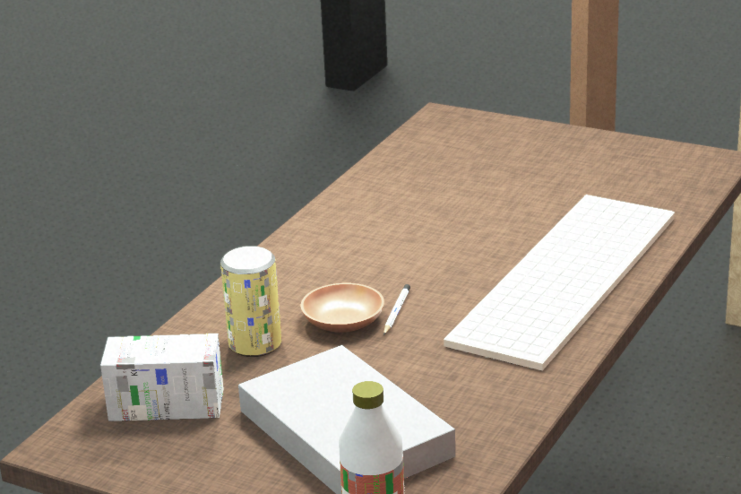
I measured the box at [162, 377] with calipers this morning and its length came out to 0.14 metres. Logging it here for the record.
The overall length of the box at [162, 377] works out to 0.14 metres.
